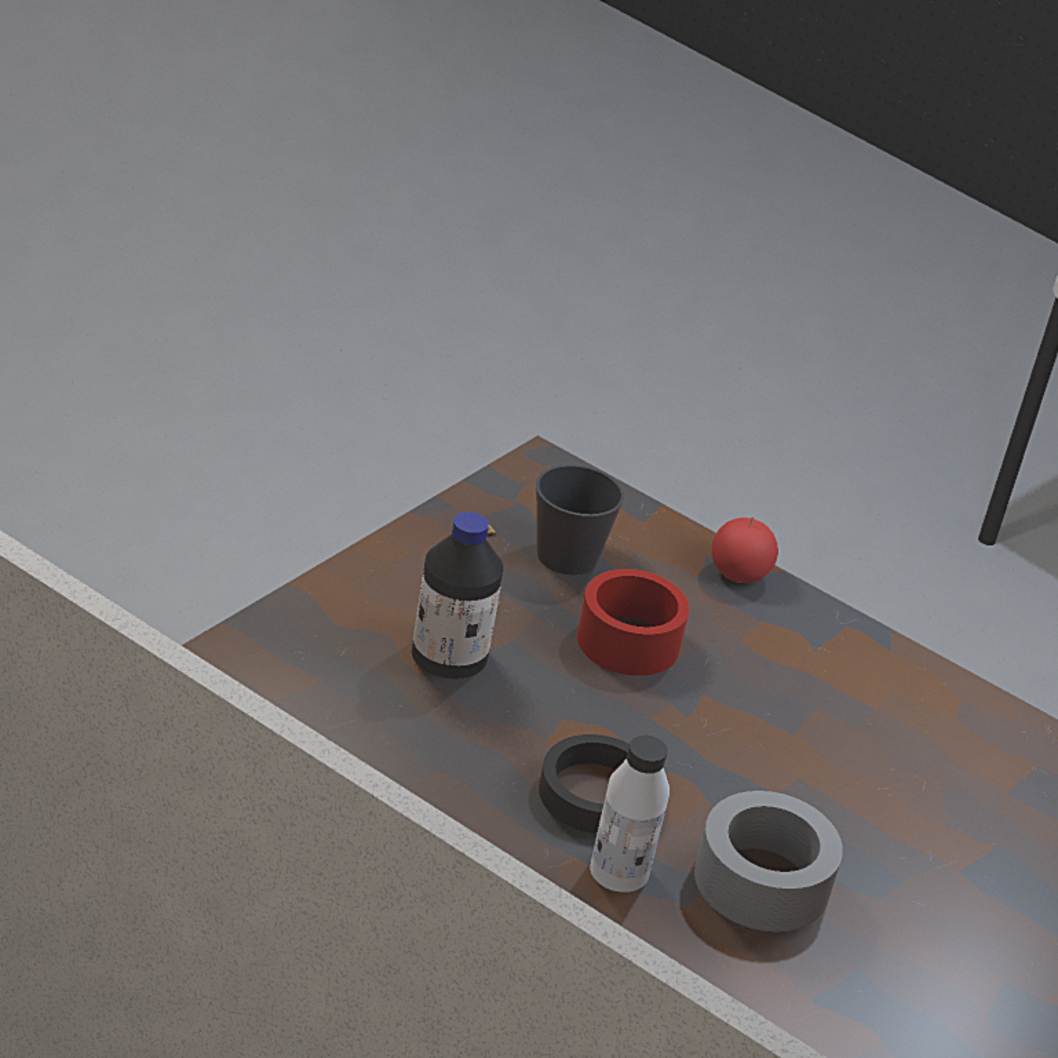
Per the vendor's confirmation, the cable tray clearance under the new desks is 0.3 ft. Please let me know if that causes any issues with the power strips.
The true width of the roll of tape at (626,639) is 0.3 ft.
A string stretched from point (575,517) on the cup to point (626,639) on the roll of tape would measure 0.5 ft.
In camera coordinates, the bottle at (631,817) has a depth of 5.7 ft.
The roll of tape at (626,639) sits 6.5 ft from the camera.
